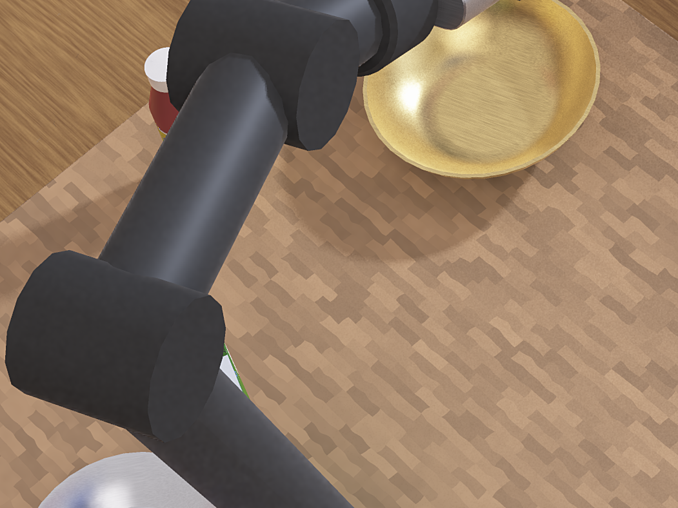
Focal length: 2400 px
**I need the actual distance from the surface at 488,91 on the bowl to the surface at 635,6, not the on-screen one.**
0.954 m.

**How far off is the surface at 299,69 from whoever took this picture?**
1.175 m.

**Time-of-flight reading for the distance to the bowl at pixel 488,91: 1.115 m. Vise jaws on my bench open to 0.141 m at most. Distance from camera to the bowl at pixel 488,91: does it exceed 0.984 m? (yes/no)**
Yes.

